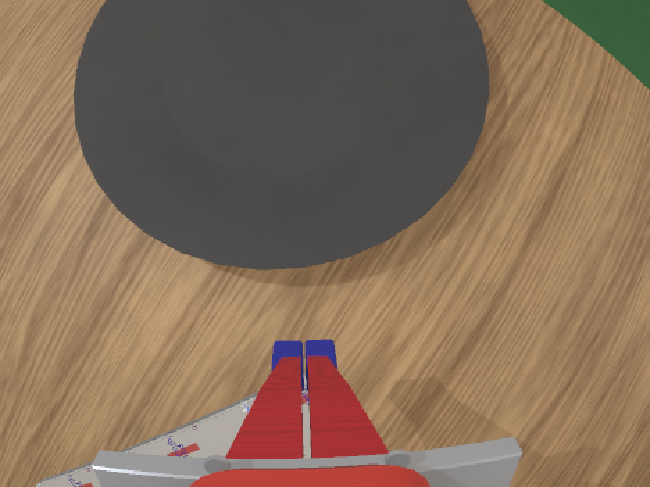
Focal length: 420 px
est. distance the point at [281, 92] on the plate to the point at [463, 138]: 10 cm.
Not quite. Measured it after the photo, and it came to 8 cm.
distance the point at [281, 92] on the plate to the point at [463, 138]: 8 cm.
